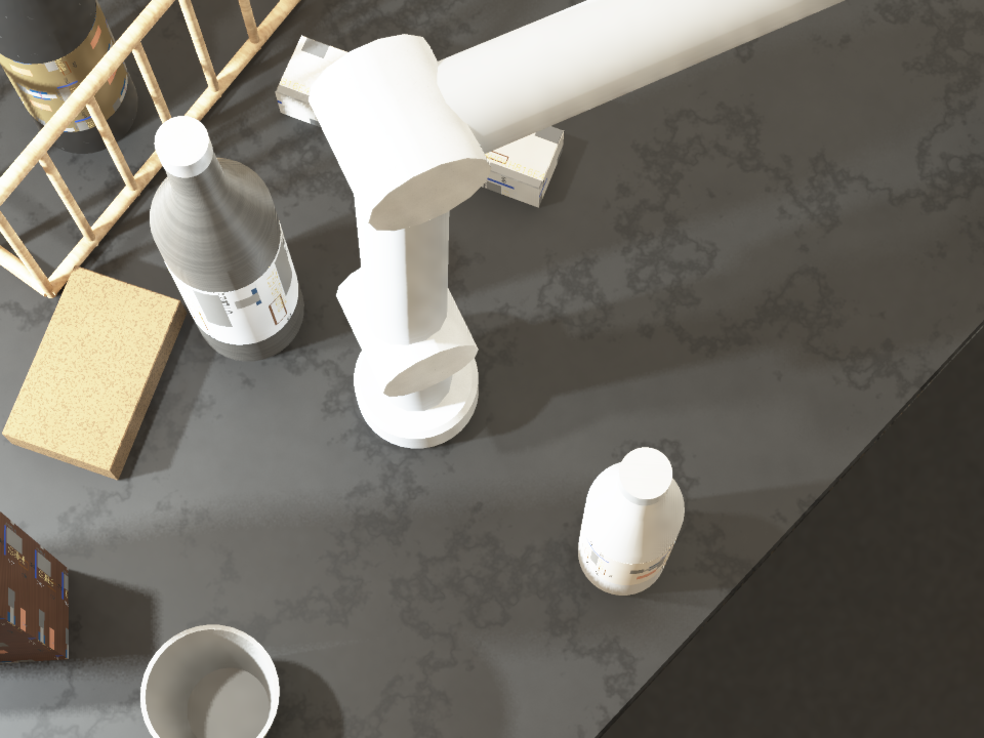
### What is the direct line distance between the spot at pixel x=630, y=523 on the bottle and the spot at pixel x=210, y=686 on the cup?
32.6 cm

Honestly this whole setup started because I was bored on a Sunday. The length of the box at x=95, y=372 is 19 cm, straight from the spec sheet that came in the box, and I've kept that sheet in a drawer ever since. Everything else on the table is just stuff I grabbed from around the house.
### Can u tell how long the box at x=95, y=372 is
19 cm

